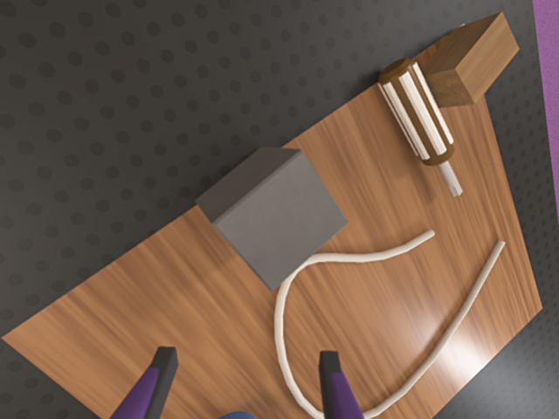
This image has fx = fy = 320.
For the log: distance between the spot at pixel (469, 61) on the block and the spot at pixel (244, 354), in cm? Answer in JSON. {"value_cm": 24.3}
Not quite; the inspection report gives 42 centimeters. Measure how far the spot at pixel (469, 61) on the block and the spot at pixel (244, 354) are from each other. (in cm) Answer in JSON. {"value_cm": 42}
